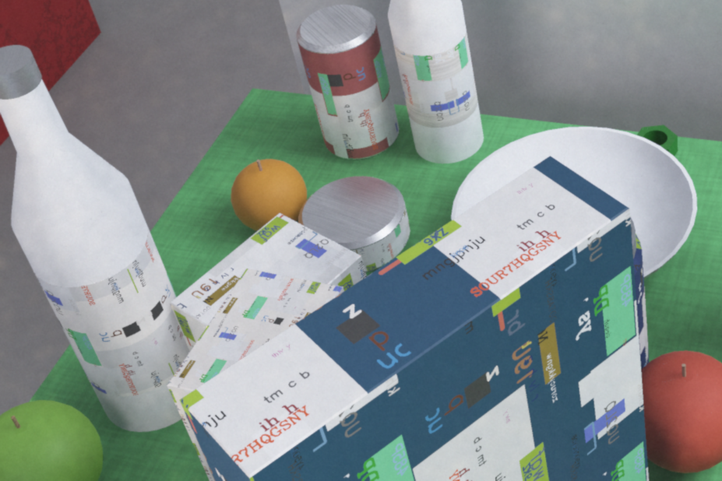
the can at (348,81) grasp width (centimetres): 6.4
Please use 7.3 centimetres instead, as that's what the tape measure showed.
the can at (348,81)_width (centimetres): 7.3
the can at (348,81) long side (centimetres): 15
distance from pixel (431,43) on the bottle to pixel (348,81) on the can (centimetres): 9.6
